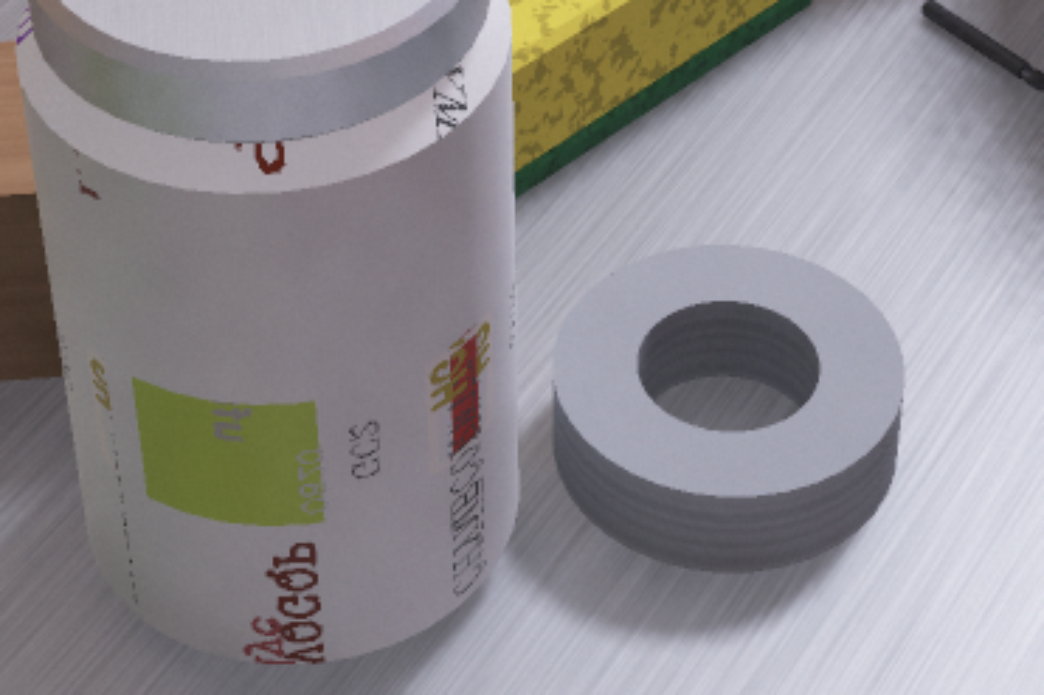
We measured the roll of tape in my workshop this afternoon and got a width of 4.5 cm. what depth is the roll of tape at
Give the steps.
Actual size ≈ 4.5 cm (your figure)
Edges: (555, 409), (899, 409)
Size in the image = 899 - 555 = 344 px
Focal length ≈ 2950 px
Distance from the camera = focal length * actual size / size in the image = 2950 * 4.5 / 344 = 38.6 cm
